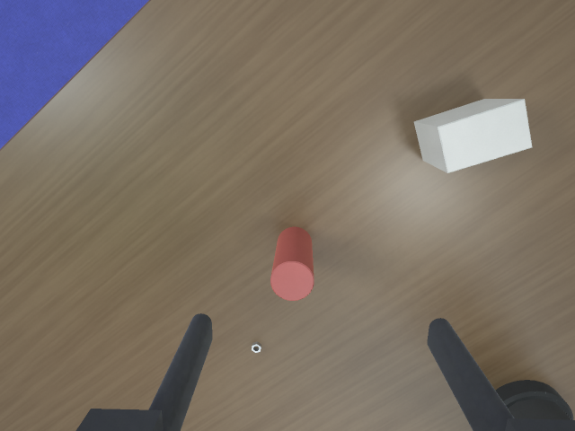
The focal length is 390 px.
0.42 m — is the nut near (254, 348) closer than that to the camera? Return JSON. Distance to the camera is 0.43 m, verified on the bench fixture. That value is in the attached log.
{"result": false}
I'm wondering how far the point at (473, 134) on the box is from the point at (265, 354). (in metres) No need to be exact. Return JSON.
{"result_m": 0.31}
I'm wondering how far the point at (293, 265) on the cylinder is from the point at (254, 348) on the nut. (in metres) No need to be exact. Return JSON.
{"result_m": 0.17}
